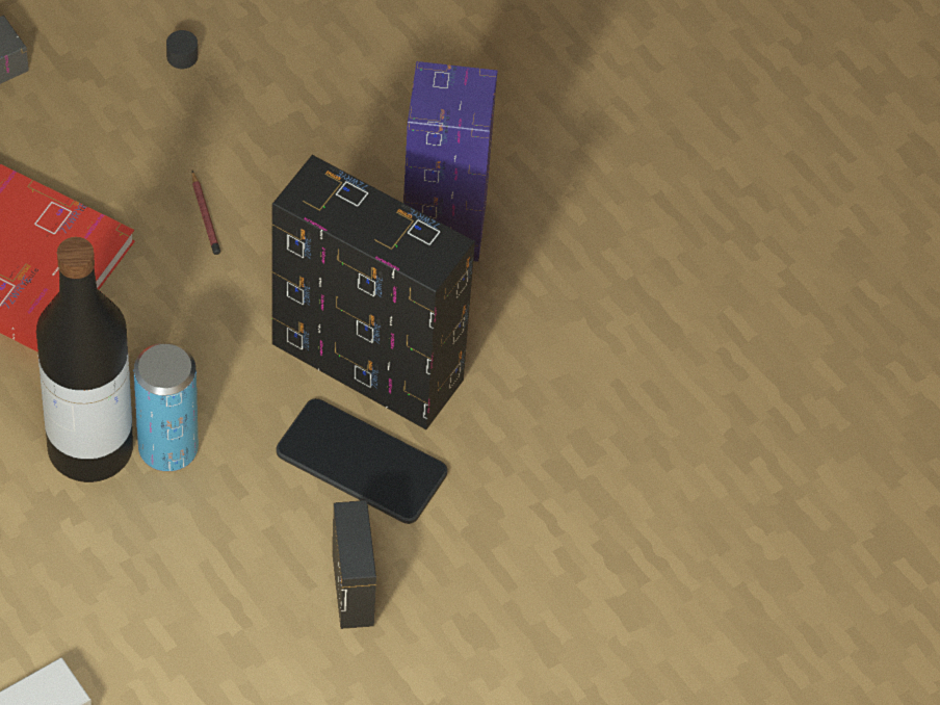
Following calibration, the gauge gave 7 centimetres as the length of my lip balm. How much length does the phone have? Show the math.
Depth ≈ 316.9 cm
Edge pixels: (292, 424), (431, 497)
Size in the image = sqrt((431 - 292)^2 + (497 - 424)^2) = 157 px
Focal length ≈ 3610 px
Physical size = depth * size in the image / focal length = 316.9 * 157 / 3610 = 13.8 cm
